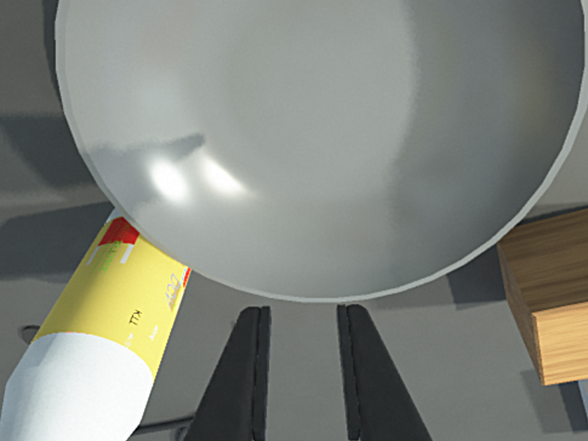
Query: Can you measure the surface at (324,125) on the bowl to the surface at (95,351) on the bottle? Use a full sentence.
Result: The direct distance between the surface at (324,125) on the bowl and the surface at (95,351) on the bottle works out to 0.122 m.
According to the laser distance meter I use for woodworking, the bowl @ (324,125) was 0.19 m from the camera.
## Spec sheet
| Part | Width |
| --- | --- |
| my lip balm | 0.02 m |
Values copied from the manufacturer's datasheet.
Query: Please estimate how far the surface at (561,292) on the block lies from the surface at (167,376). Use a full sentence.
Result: The segment joining the surface at (561,292) on the block and the surface at (167,376) has a length of 0.254 m.
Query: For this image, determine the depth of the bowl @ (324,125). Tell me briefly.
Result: The bowl @ (324,125) is at a depth of 0.19 m.
